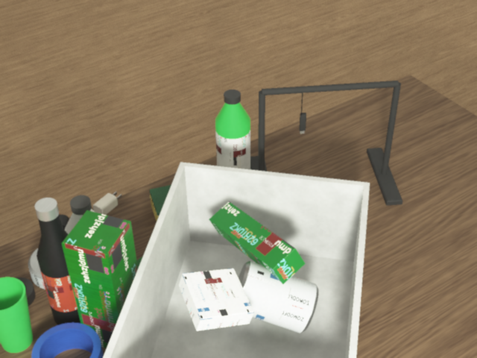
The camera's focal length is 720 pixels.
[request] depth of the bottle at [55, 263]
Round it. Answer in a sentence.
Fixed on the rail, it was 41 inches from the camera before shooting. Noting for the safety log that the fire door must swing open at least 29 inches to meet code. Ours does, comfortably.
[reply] You said it's 41 inches.
